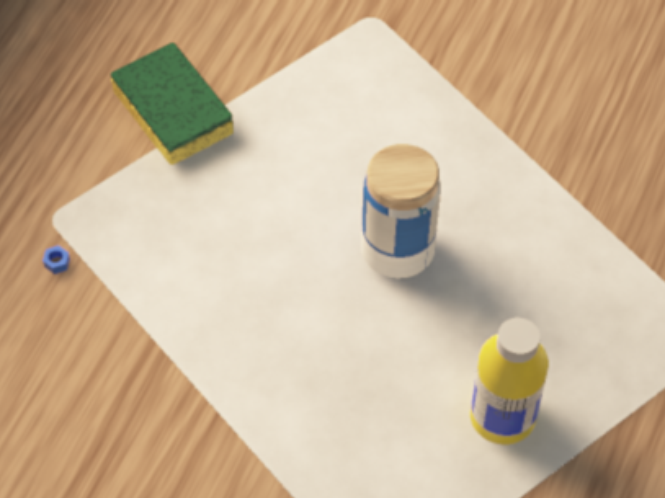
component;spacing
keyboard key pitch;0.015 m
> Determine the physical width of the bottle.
Roughly 0.05 m.
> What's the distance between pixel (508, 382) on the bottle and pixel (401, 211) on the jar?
My estimate is 0.17 m.
